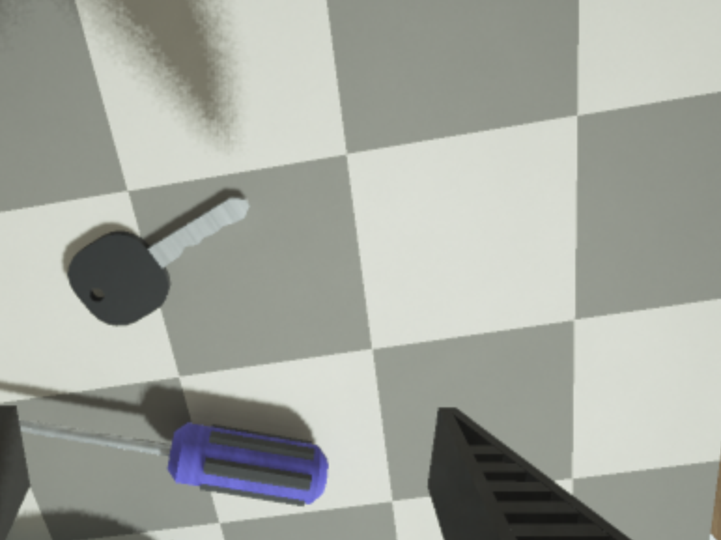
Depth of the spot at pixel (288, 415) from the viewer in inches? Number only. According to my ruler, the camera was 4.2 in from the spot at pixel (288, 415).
4.2
